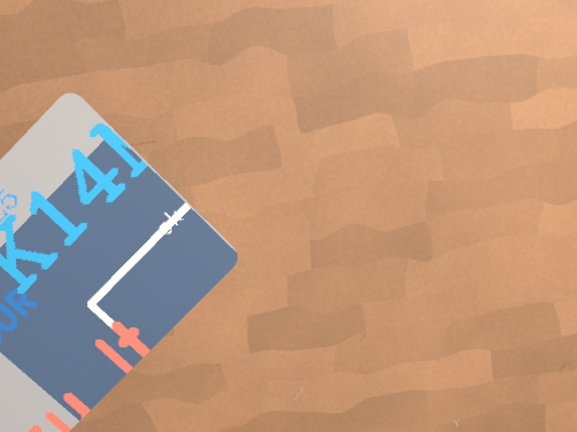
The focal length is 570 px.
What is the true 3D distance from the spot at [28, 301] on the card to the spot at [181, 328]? 3.6 cm
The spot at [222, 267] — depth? 13.2 cm
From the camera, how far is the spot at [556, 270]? 14.7 cm
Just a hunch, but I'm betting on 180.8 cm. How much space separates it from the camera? 14.7 cm
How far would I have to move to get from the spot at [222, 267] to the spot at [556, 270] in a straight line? 8.2 cm
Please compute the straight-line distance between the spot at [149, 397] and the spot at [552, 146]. 11.3 cm
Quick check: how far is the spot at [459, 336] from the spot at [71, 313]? 9.4 cm
